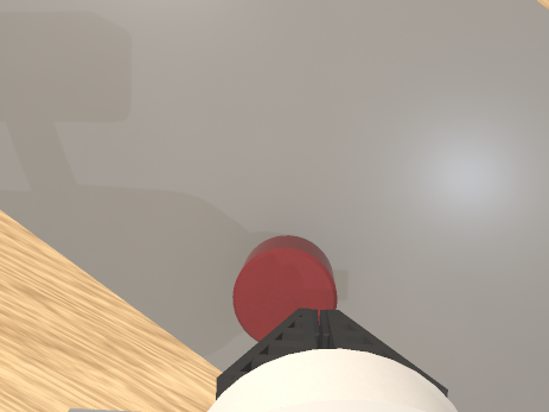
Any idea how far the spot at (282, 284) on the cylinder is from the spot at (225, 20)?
The segment joining the spot at (282, 284) on the cylinder and the spot at (225, 20) has a length of 11.1 cm.
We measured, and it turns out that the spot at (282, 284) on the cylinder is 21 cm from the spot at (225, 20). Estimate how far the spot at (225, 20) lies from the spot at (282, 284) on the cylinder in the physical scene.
Straight-line distance, the spot at (282, 284) on the cylinder to the spot at (225, 20): 21 cm.
